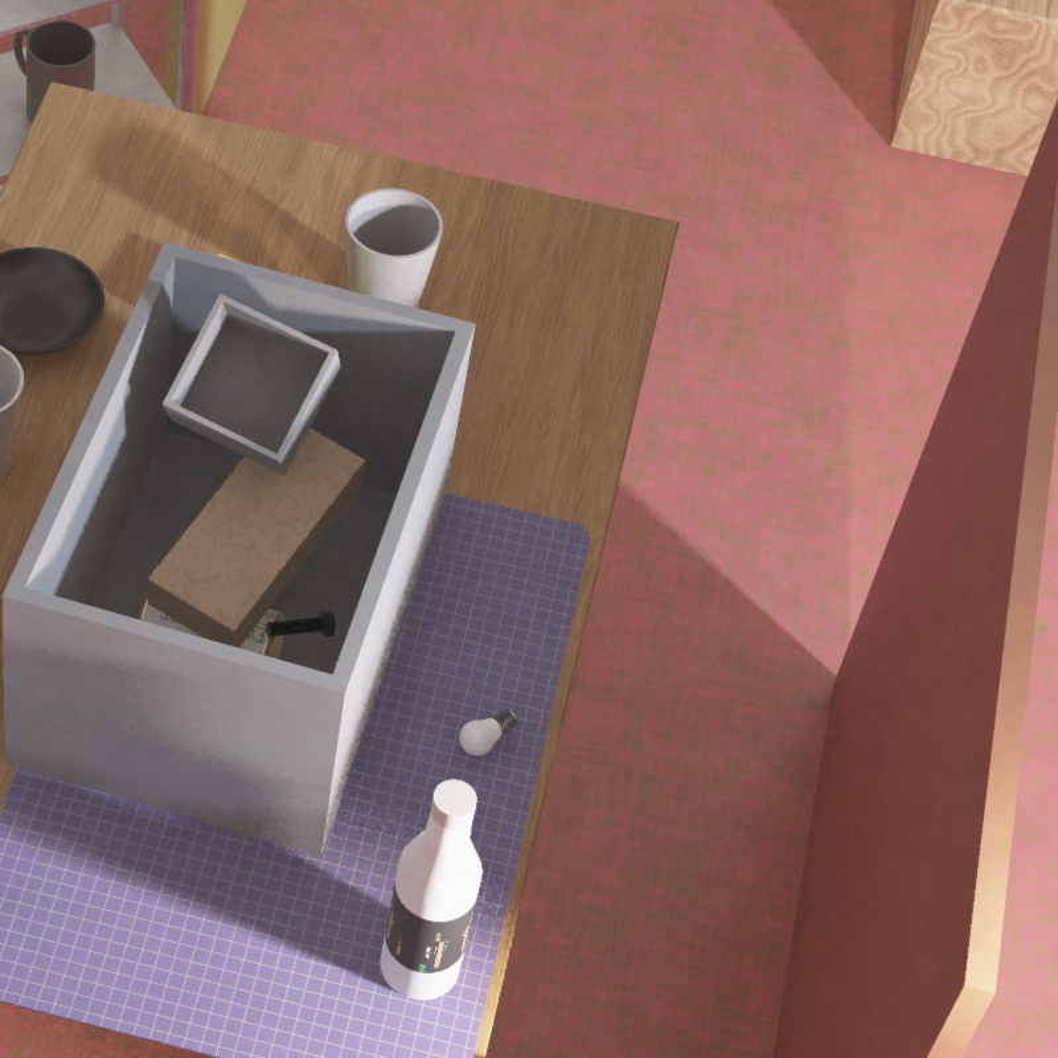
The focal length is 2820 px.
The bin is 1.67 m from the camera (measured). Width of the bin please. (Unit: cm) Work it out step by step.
Distance from the camera = 167.0 cm, as given
Edge pixels: (189, 353), (315, 415)
Apparent size = sqrt((315 - 189)**2 + (415 - 353)**2) = 140 px
Real size = distance from the camera * apparent size / focal length = 167.0 * 140 / 2820 = 8.3 cm
